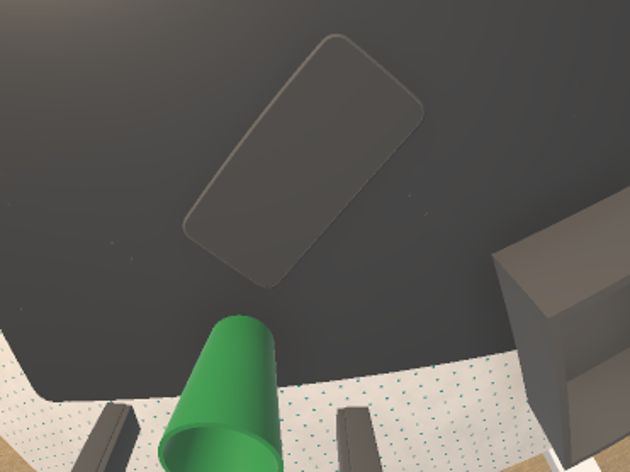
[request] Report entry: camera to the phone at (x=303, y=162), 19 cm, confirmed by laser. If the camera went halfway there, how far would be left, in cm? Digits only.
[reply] 9.5
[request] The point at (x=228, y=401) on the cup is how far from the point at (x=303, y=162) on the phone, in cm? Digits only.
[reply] 10.8
